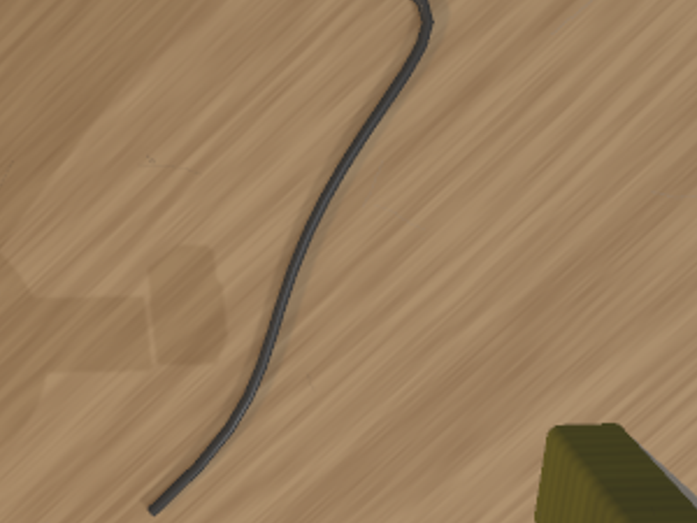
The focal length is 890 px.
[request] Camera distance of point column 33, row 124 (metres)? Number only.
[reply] 0.289
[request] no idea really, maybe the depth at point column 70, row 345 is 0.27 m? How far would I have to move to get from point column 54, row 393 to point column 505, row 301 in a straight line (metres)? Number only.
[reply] 0.158
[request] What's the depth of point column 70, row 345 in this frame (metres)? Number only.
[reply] 0.295
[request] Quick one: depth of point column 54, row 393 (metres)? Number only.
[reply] 0.295
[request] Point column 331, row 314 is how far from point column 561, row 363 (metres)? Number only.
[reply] 0.081
